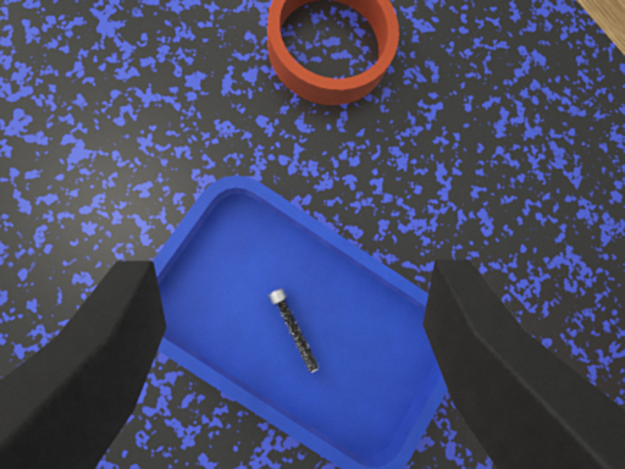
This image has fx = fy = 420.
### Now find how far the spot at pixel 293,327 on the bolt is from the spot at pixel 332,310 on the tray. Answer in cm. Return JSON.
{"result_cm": 3}

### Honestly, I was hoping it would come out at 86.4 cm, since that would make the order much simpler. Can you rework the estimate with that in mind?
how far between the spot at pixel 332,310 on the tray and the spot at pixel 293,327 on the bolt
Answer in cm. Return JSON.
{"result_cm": 3}

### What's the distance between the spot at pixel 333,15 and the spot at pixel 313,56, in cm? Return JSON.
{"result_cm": 3.8}

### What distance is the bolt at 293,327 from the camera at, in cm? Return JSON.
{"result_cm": 27}

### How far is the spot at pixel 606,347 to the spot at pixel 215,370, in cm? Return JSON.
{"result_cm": 27.8}

